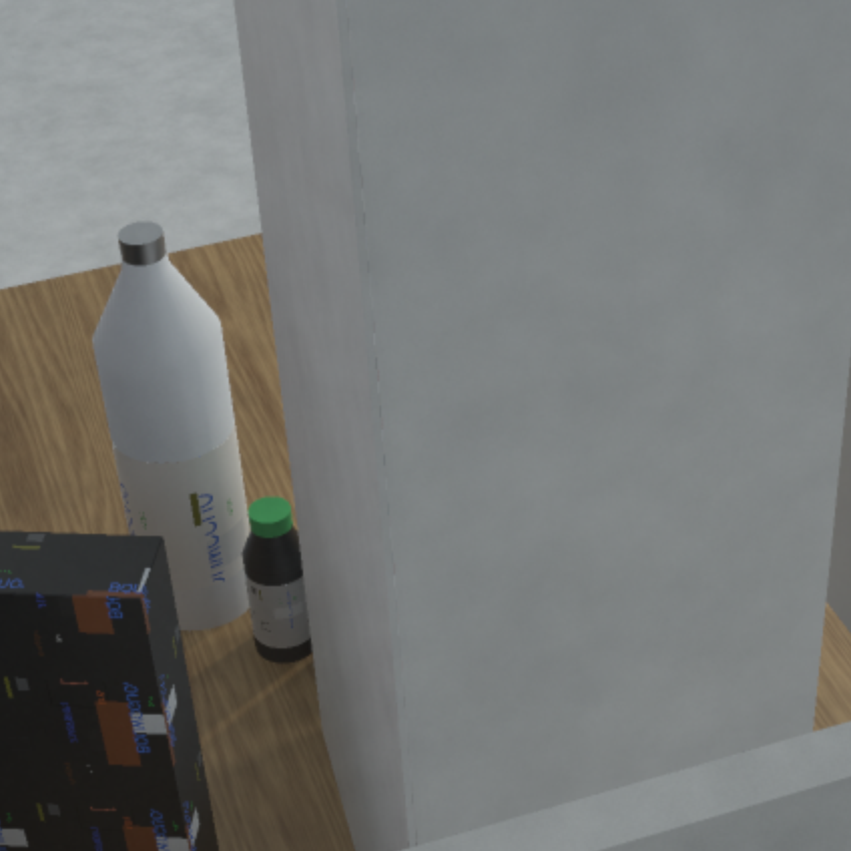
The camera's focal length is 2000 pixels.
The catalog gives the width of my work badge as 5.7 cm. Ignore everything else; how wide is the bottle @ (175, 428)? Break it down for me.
Depth ≈ 138.2 cm
Edges: (110, 437), (230, 414)
Apparent span = √((230 − 110)² + (437 − 414)²) = 122 px
Real span = depth × apparent span ÷ focal length = 138.2 × 122 ÷ 2000 = 8.4 cm
